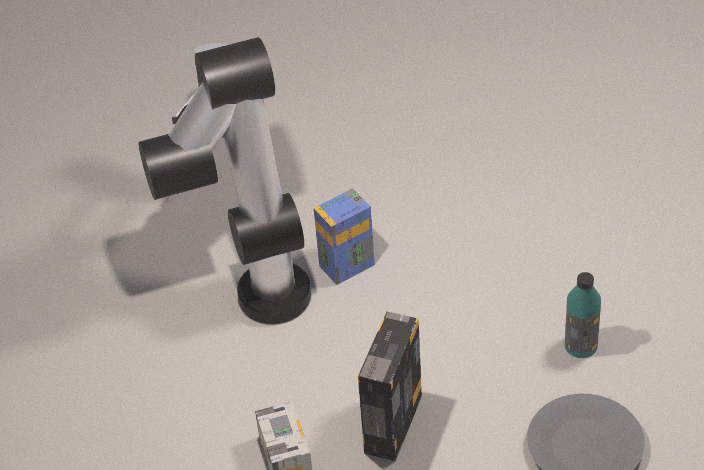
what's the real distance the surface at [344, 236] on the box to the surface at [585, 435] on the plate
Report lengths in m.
0.6 m
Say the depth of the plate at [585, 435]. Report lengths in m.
3 m
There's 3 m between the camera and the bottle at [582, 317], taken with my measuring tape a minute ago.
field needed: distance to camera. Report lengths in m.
3 m
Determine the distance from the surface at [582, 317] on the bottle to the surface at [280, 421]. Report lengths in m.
0.6 m
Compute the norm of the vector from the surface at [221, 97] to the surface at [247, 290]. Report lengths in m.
0.5 m
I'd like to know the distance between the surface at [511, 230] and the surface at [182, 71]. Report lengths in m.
0.9 m
